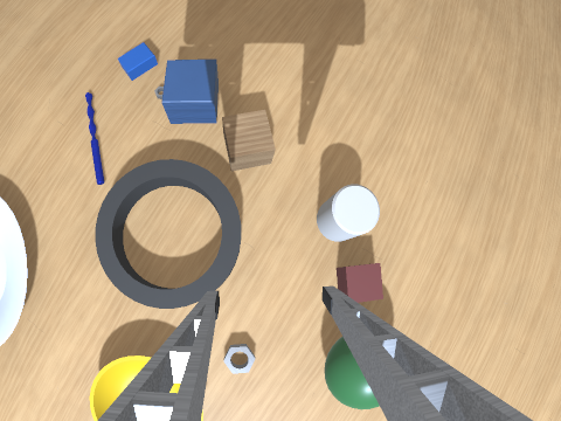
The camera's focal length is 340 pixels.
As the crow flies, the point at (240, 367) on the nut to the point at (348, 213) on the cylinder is 0.129m.
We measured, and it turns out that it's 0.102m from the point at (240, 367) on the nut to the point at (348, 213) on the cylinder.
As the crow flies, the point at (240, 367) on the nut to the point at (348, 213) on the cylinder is 0.102m.
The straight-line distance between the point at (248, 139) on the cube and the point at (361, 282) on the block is 0.098m.
